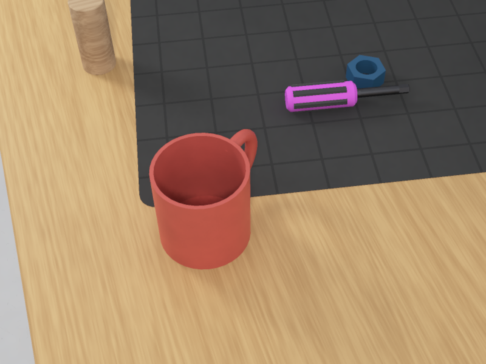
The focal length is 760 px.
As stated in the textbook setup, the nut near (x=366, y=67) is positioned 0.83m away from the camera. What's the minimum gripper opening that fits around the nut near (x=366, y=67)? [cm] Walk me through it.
Depth = 83.0 cm (given)
Opposite edges: (347, 70), (384, 74)
Apparent size = √((384 − 347)² + (74 − 70)²) = 37 px
Actual size = depth × apparent size / focal length = 83.0 × 37 / 760 = 4.0 cm
